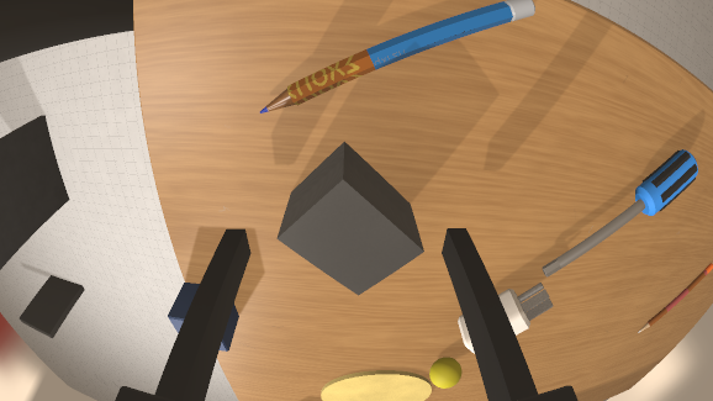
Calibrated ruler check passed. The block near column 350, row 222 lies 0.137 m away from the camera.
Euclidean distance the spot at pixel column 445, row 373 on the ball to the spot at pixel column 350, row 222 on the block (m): 0.214
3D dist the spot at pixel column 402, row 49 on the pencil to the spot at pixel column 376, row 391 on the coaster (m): 0.341
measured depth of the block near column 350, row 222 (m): 0.137
